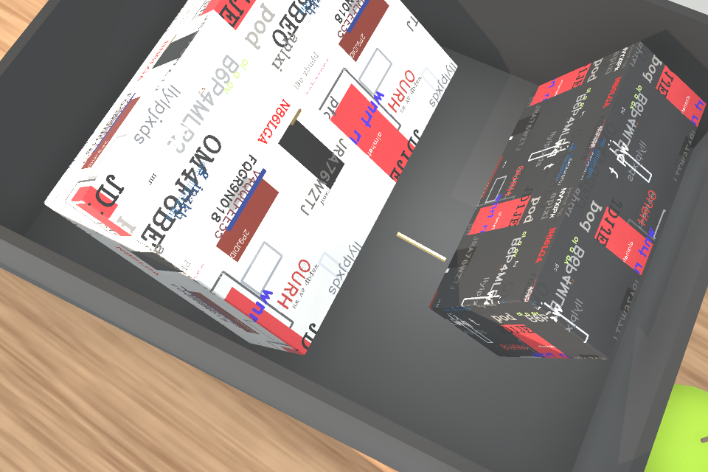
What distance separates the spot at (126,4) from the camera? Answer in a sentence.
That's 20.6 in.
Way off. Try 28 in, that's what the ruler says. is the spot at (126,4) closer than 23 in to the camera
no
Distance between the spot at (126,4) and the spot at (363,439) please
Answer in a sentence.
I get 17.5 in.
